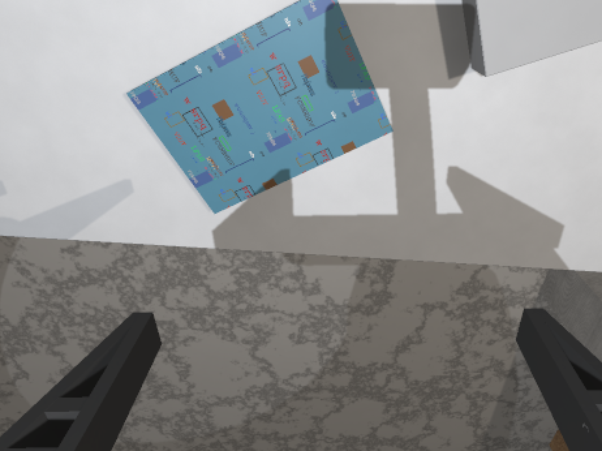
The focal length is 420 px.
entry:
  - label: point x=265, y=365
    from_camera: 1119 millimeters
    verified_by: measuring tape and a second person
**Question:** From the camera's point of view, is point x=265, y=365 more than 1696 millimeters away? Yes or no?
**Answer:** no

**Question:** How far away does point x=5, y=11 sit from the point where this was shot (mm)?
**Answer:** approx. 261 millimeters

